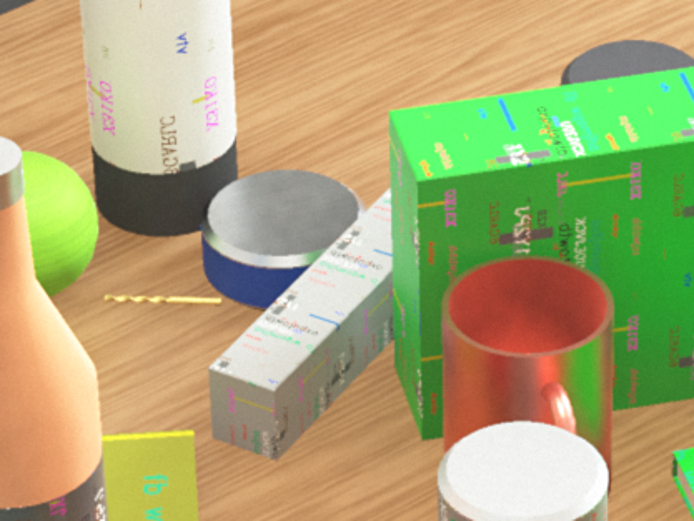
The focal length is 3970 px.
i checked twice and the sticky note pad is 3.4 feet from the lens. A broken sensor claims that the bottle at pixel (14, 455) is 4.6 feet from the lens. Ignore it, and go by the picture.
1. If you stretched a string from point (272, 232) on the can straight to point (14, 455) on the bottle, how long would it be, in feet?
1.3
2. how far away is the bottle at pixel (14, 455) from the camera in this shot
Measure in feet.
5.4
